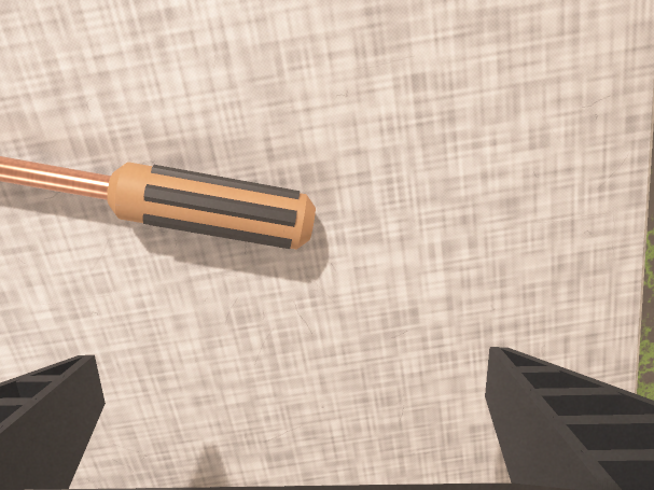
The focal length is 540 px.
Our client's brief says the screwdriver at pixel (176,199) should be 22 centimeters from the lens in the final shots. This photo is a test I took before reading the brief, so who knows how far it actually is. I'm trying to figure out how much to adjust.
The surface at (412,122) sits 14.7 centimeters from the camera.
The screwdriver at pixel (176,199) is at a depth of 13.6 centimeters.
